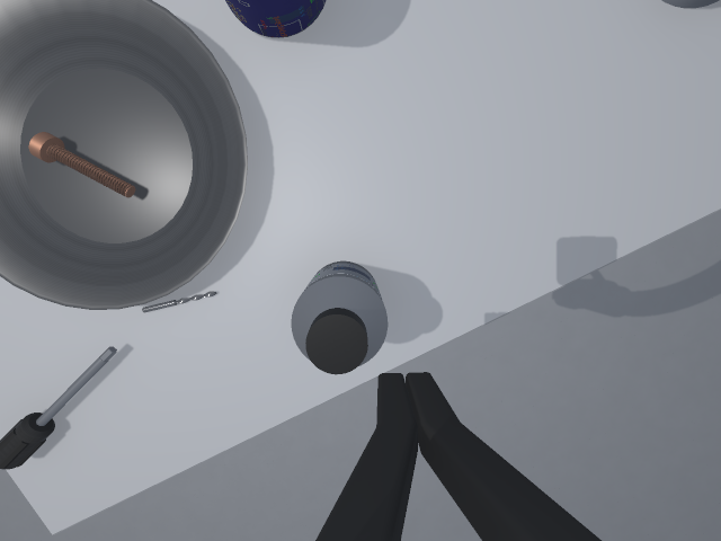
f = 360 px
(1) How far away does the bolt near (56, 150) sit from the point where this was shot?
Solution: Somewhere near 25.1 cm.
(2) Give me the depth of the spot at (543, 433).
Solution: Depth: 113.2 cm.
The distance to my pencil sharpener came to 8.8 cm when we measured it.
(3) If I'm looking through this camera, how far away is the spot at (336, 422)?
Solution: It's roughly 111.4 cm from the lens.
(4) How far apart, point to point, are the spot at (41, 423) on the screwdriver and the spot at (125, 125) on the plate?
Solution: 23.6 cm
